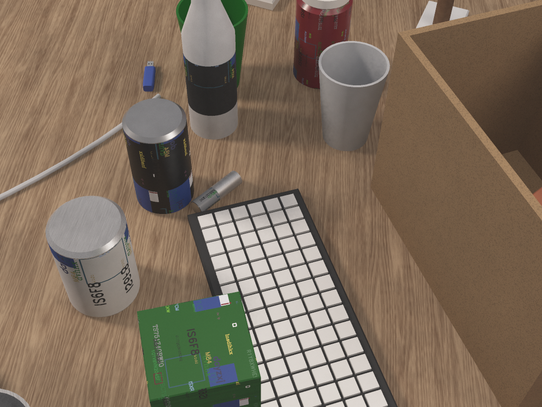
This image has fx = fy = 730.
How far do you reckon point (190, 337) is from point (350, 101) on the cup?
40.9 cm.
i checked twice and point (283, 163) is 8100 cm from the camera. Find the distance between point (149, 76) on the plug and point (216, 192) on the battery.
22.5 cm.
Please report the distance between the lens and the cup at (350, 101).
80.9 cm.
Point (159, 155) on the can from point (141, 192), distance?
7.4 cm.
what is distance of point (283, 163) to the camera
It looks closer to 87 cm, so I'd double-check that 8100 cm.
